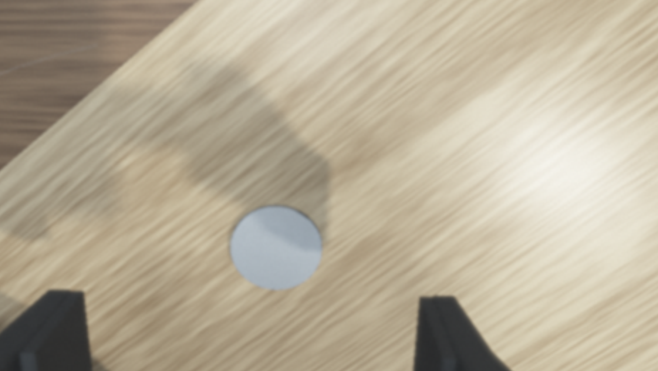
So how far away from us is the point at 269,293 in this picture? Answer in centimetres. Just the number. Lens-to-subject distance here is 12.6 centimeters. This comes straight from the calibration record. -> 12.6
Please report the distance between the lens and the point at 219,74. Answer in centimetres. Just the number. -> 10.8
